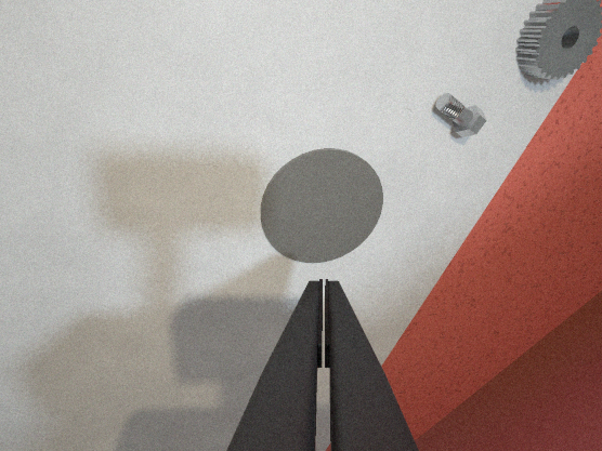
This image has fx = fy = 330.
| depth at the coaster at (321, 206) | 23.8 centimetres |
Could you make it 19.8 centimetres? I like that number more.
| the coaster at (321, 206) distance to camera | 23.8 centimetres |
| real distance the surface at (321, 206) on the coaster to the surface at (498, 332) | 31.1 centimetres |
